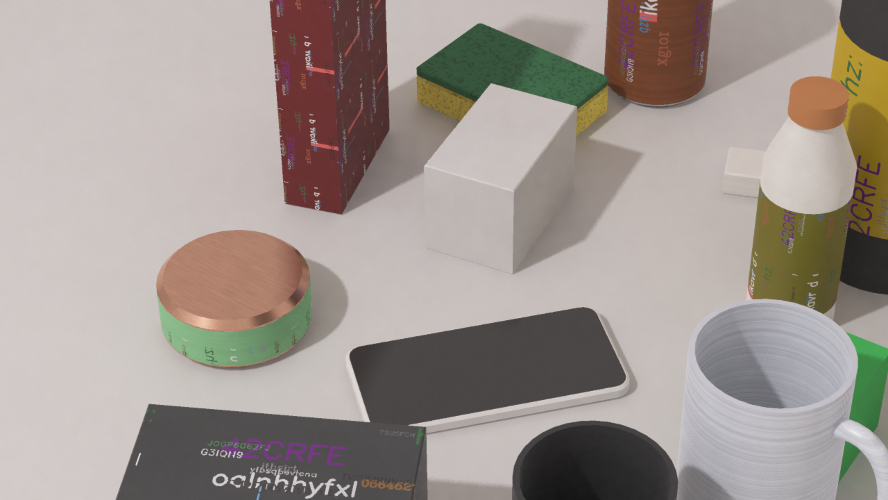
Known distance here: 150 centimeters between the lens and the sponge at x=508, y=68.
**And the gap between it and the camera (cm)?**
150 centimeters

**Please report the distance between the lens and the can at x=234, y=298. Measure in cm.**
128.4 centimeters

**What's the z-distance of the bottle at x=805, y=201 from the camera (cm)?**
123.8 centimeters

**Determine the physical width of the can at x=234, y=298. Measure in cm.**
9.8 centimeters

